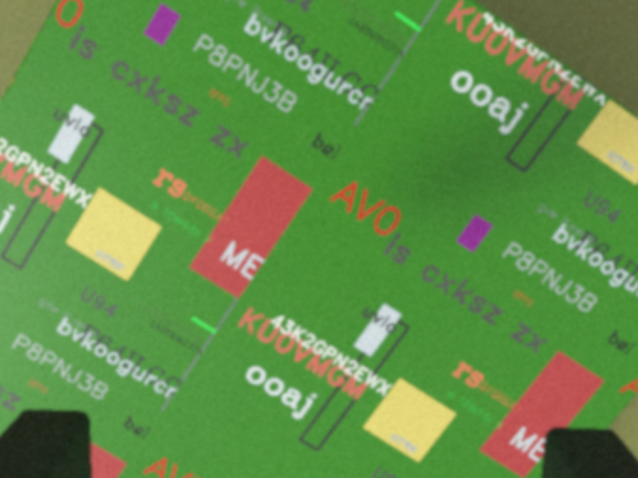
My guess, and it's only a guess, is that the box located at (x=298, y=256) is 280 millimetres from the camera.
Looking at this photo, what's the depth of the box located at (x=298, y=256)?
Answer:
167 millimetres
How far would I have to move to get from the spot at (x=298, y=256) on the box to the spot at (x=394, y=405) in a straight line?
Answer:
45 millimetres
